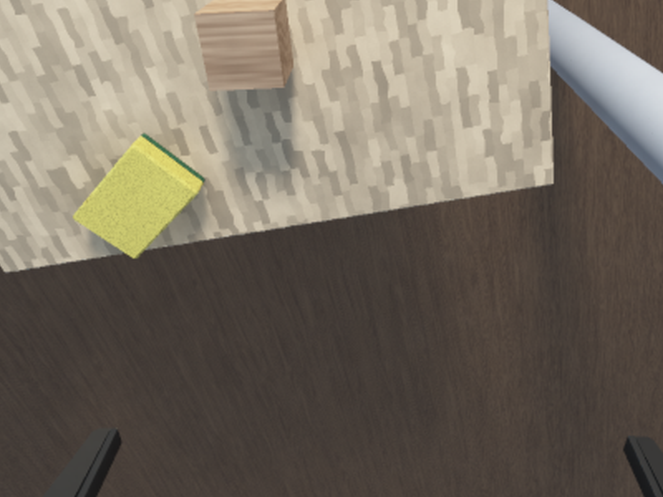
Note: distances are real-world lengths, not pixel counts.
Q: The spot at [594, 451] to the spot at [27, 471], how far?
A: roughly 198.7 centimeters
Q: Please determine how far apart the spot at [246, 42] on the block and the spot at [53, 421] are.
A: Approximately 192.8 centimeters.
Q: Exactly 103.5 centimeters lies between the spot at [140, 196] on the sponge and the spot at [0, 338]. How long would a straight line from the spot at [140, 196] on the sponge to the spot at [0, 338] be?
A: You said it's 103.5 centimeters.
